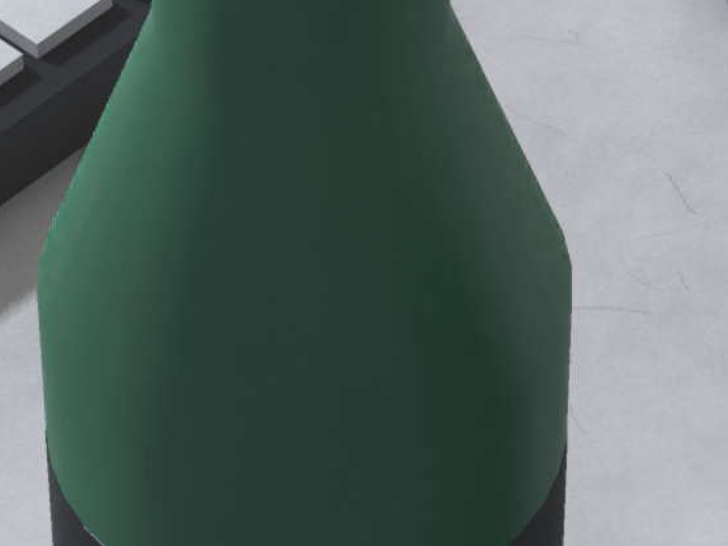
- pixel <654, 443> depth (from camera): 75.3 cm
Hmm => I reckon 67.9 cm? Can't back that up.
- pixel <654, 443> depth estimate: 75.3 cm
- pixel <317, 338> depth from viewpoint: 55.5 cm
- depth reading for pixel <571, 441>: 75.3 cm
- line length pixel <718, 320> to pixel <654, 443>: 2.7 cm
